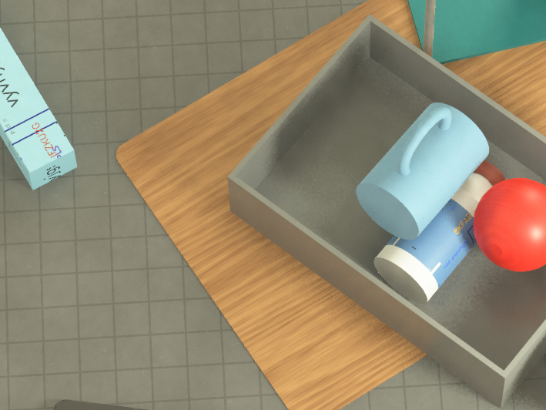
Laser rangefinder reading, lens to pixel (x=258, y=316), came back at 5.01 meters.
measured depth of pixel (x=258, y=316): 5.01 meters
